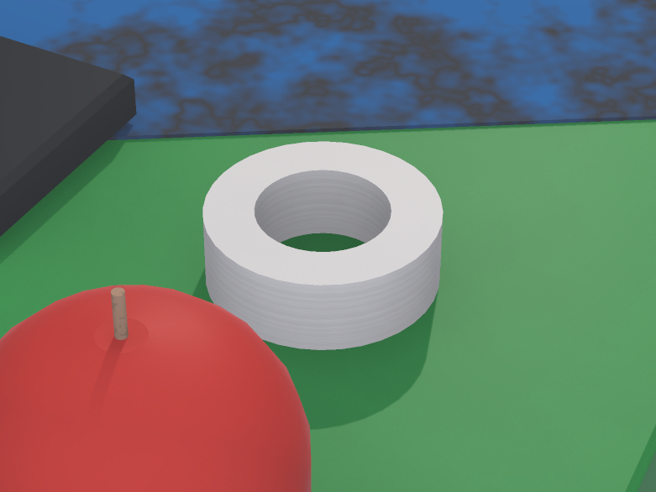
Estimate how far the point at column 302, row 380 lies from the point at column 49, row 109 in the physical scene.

108 mm

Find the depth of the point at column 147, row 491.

340 mm

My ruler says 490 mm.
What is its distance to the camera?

490 mm

